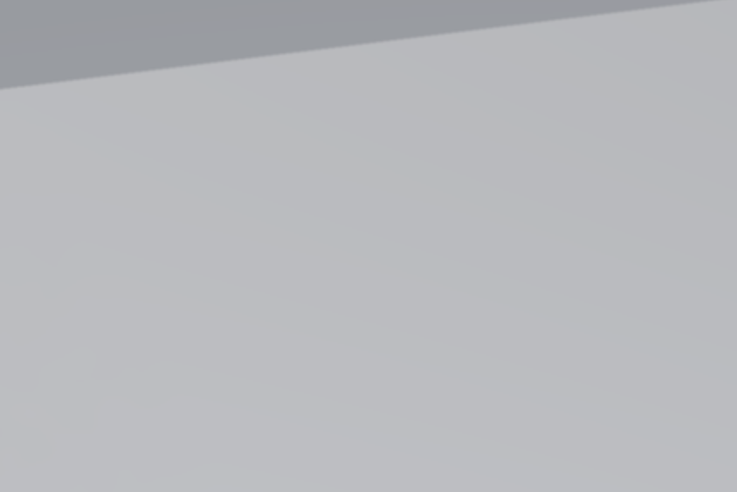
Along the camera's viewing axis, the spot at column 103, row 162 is 273mm out.
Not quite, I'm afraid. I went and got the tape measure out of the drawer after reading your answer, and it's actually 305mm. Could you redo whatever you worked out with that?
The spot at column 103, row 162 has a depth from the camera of 305mm.
